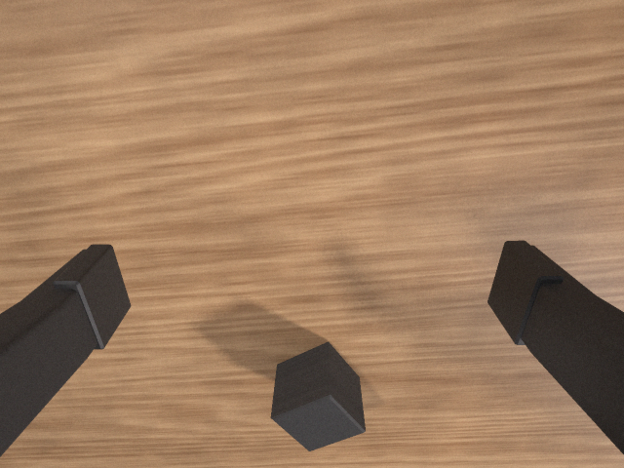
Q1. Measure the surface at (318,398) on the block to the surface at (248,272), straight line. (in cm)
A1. I'd say 9.4 cm.

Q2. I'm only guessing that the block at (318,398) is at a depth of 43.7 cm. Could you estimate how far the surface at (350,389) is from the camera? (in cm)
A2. 26.8 cm or so.

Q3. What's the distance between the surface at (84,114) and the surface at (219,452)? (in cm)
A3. 32.2 cm

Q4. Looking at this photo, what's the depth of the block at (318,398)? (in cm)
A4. It's 24 cm away.

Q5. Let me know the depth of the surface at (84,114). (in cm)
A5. It's roughly 19.4 cm from the lens.

